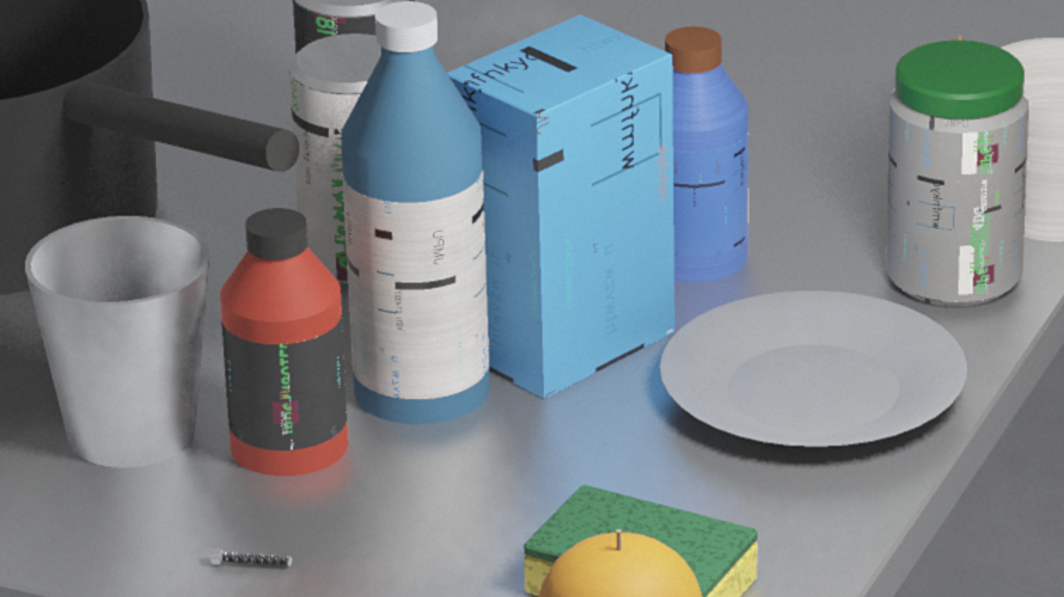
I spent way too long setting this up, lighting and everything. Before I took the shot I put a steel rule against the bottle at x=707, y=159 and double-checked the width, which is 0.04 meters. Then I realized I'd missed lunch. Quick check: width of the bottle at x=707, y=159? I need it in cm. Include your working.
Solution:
True span = 4.0 cm, as given
No estimate is needed, so the answer is 4.0 cm.
